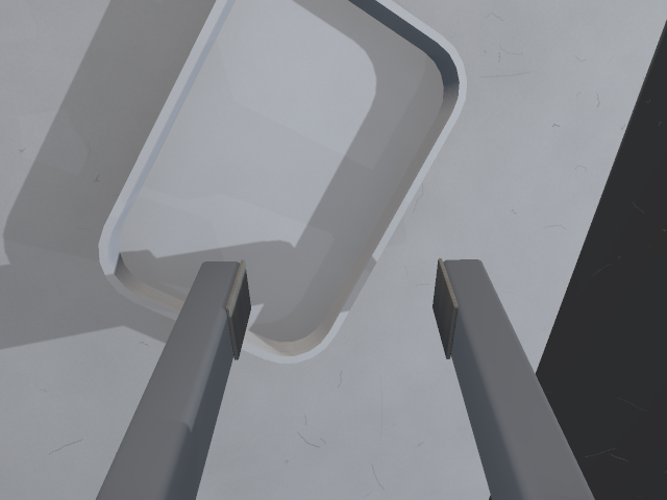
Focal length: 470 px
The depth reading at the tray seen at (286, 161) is 16.5 cm.
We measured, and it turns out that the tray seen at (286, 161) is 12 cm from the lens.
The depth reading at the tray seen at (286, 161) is 12 cm.
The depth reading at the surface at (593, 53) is 13.1 cm.
